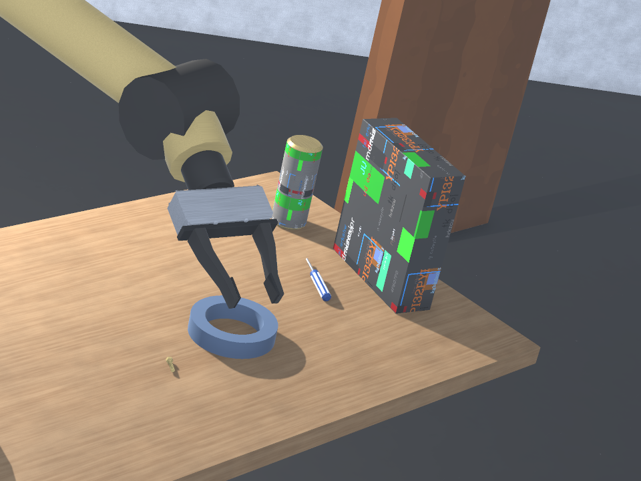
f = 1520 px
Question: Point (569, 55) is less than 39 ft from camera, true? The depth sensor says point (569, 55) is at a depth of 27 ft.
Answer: yes

